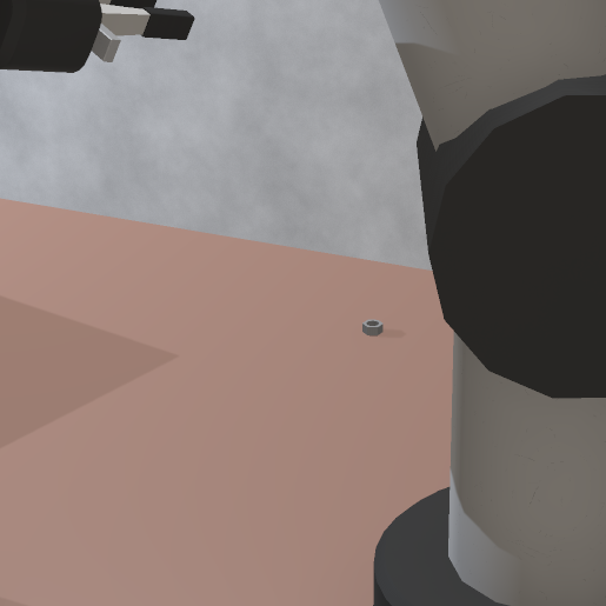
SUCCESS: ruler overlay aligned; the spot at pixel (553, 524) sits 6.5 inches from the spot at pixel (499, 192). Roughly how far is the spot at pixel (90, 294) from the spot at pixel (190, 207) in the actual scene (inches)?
I get 25.6 inches.
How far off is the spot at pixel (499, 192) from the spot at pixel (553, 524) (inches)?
Based on your figure, 6.5 inches.
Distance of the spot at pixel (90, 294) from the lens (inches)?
The depth is 48 inches.
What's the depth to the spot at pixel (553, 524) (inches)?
Depth: 29.4 inches.
